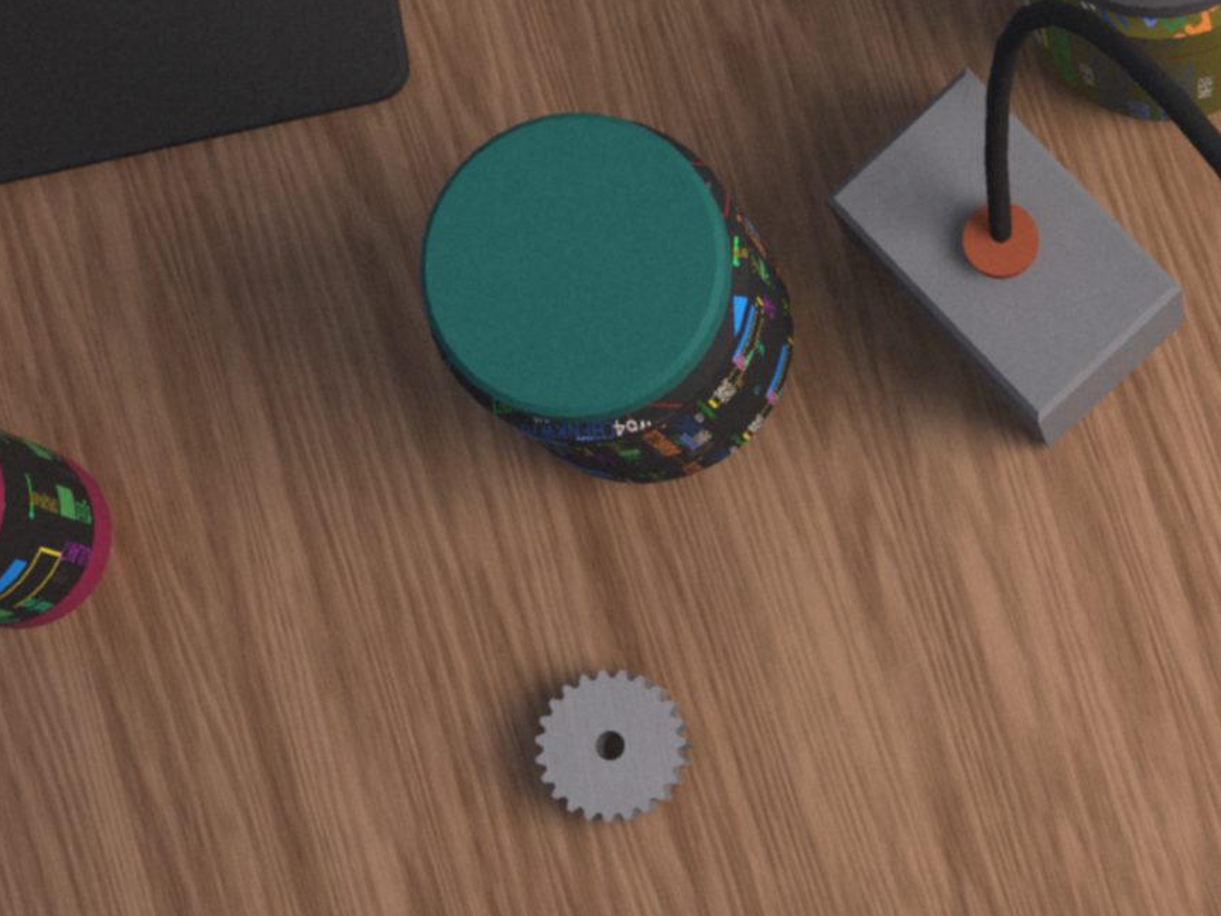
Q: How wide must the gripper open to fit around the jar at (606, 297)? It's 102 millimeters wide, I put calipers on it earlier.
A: 102 millimeters
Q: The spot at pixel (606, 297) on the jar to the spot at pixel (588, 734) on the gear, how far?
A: Approximately 181 millimeters
